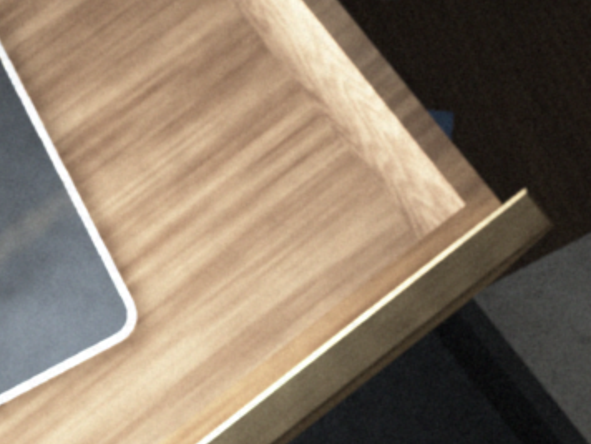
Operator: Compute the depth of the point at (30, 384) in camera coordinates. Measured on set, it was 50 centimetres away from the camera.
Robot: 50 centimetres
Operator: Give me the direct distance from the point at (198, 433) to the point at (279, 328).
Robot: 12.5 centimetres
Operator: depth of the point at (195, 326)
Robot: 50.9 centimetres
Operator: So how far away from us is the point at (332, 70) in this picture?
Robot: 43.5 centimetres
